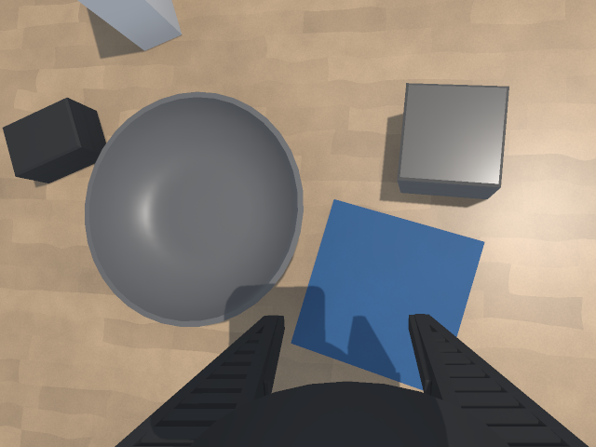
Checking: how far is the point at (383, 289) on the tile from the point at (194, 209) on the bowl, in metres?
Measured in 3D, the distance from the point at (383, 289) on the tile to the point at (194, 209) on the bowl is 0.121 metres.
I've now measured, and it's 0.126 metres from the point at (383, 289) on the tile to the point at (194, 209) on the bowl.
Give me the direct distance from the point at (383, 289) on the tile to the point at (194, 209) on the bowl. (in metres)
Going straight from the point at (383, 289) on the tile to the point at (194, 209) on the bowl covers 0.126 metres.
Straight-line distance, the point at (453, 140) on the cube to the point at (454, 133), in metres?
The direct distance between the point at (453, 140) on the cube and the point at (454, 133) works out to 0.003 metres.
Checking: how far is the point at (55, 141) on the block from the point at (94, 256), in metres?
The point at (55, 141) on the block and the point at (94, 256) are 0.076 metres apart.
